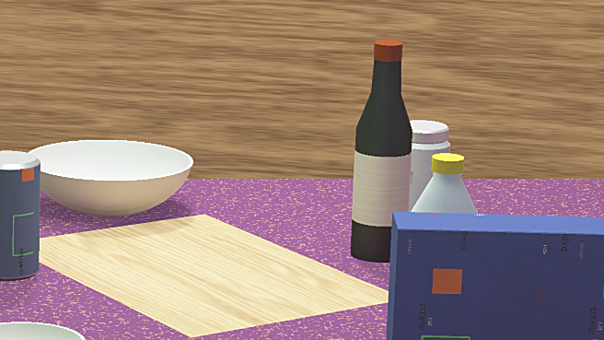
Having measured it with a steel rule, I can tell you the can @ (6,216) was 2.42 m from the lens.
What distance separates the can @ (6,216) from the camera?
2.42 m
